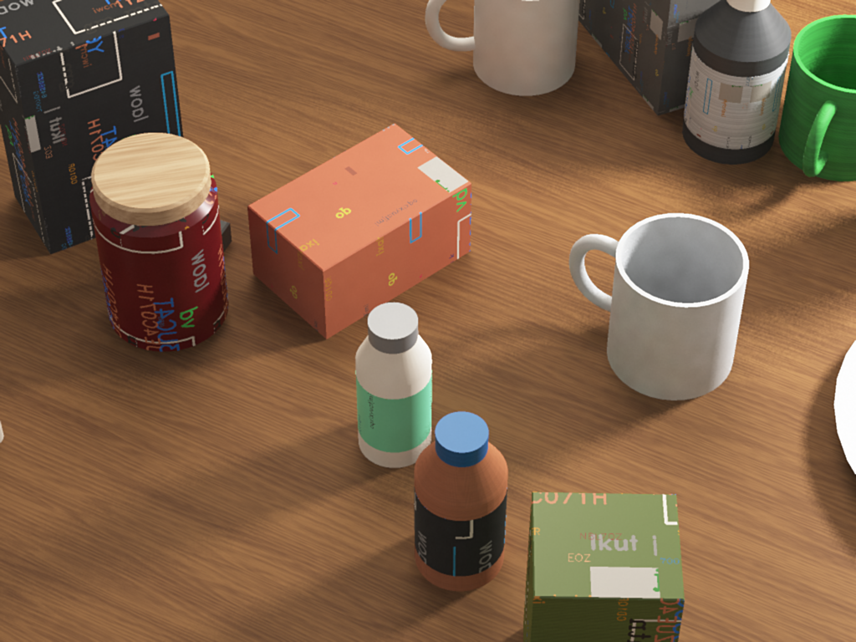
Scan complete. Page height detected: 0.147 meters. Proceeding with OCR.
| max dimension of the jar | 0.144 meters |
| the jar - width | 0.078 meters |
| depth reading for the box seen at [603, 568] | 1.051 meters |
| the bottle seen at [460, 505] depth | 1.139 meters |
